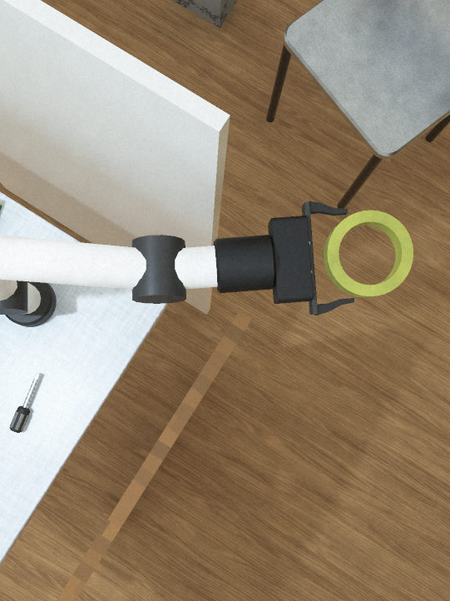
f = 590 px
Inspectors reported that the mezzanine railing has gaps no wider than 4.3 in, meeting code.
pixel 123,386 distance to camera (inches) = 73.8
